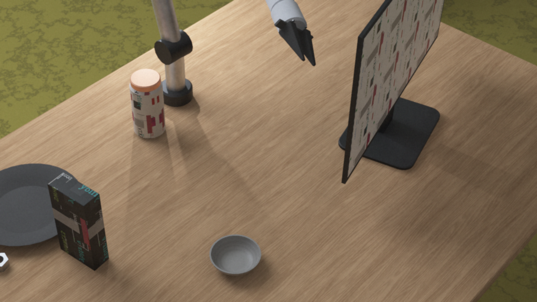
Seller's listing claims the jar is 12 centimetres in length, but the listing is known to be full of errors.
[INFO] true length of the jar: 15 centimetres
